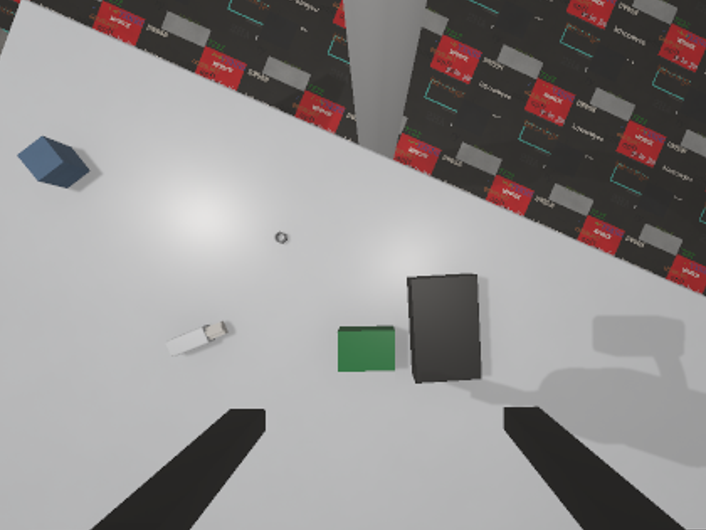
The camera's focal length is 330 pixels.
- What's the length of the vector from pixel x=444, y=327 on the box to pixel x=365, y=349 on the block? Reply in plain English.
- I'd say 2.8 inches.
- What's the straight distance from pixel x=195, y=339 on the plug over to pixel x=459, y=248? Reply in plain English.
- Straight line: 9.9 inches.
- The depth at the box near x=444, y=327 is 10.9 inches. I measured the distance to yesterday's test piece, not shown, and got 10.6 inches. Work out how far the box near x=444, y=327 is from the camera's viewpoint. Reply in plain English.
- From what you told me, 10.9 inches.
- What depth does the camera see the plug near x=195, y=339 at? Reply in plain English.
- 12 inches.
